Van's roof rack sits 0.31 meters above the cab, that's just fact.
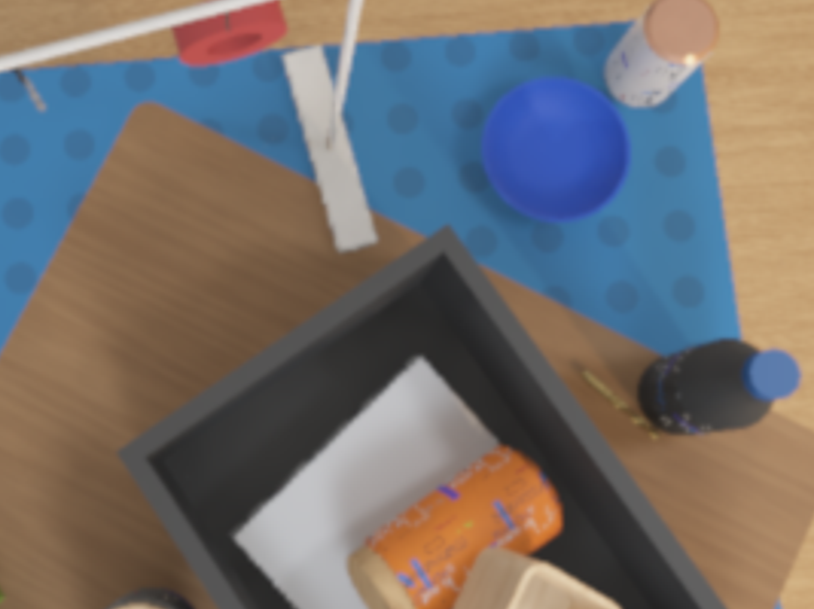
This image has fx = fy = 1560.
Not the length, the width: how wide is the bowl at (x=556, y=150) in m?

0.11 meters

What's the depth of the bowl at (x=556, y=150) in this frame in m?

1.198 meters

